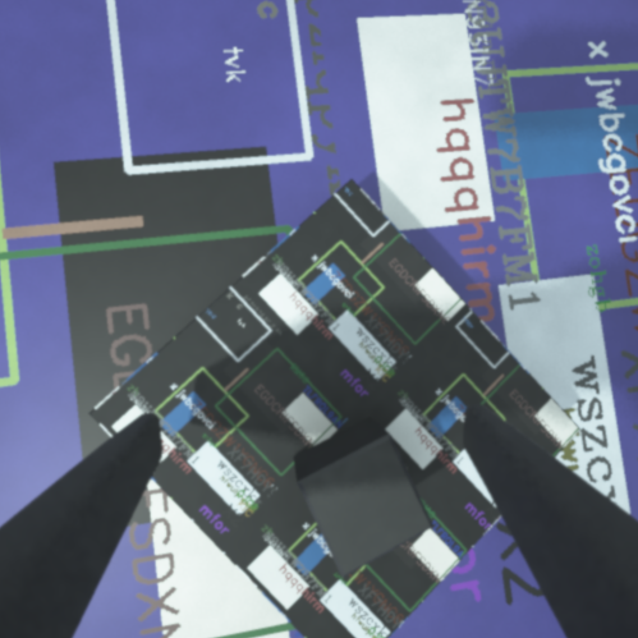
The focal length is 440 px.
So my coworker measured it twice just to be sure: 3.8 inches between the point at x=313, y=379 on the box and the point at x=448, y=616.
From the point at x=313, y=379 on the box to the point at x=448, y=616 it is 3.8 inches.
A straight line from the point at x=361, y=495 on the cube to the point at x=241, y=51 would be 5.8 inches long.
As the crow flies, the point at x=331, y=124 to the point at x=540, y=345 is 4.3 inches.
